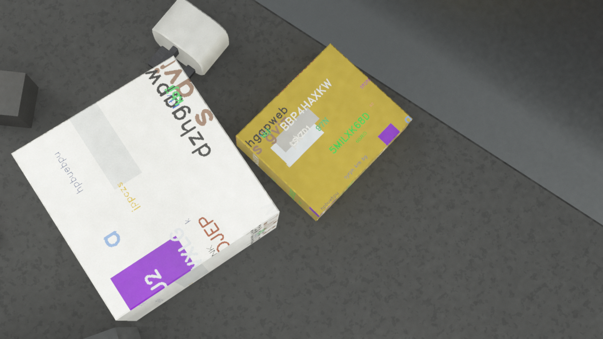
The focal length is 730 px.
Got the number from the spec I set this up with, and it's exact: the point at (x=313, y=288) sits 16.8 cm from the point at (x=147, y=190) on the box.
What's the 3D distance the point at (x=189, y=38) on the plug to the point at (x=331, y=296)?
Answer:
24.3 cm
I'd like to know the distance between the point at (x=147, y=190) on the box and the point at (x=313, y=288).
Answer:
16.8 cm
